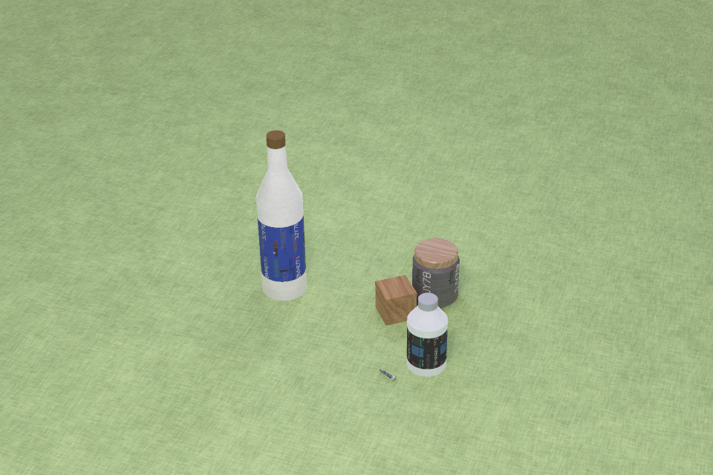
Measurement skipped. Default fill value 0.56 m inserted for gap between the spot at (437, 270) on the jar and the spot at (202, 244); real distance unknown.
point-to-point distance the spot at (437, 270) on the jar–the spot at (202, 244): 0.46 m.
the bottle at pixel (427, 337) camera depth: 1.89 m.
